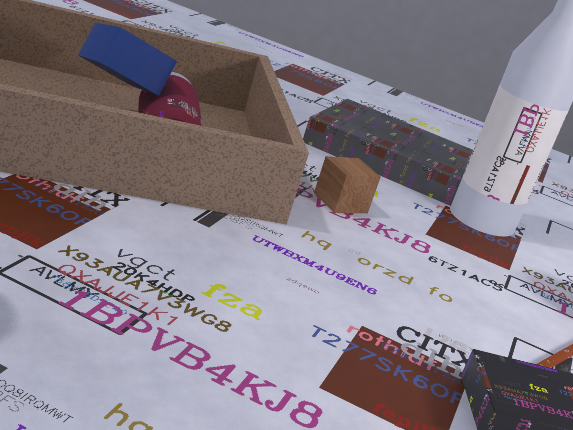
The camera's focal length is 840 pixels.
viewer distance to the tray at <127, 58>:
32in.
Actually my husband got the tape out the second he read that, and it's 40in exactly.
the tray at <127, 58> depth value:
40in.
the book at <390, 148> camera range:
49in.
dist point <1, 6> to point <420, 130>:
26in.
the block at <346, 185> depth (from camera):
42in.
